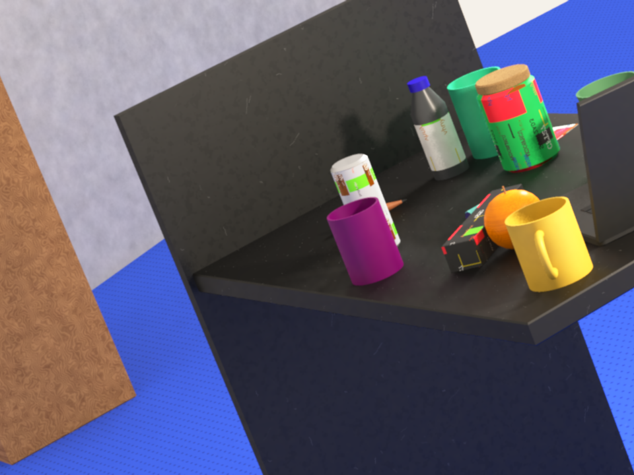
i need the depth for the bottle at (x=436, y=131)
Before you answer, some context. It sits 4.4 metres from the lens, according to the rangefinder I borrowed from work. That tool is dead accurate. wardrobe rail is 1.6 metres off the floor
4.4 metres
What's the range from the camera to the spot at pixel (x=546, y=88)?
9.43 metres
